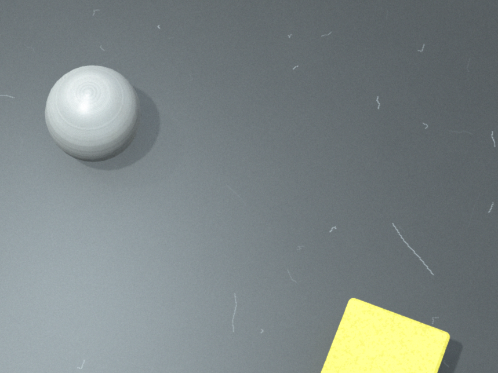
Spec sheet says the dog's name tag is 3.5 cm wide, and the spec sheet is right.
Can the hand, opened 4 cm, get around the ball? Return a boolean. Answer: False
